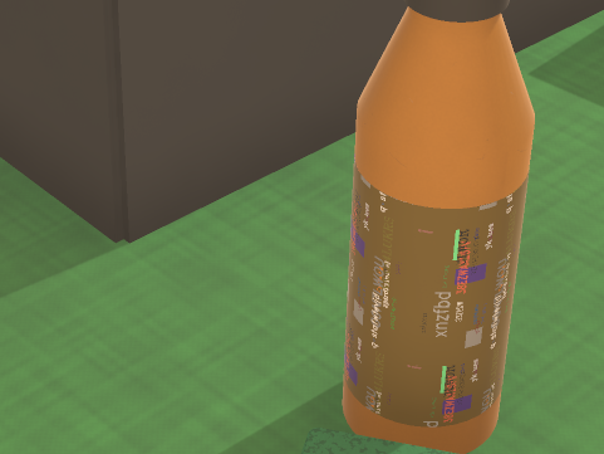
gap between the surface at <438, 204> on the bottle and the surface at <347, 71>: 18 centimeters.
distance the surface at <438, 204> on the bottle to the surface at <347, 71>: 18 centimeters
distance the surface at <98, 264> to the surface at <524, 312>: 14 centimeters
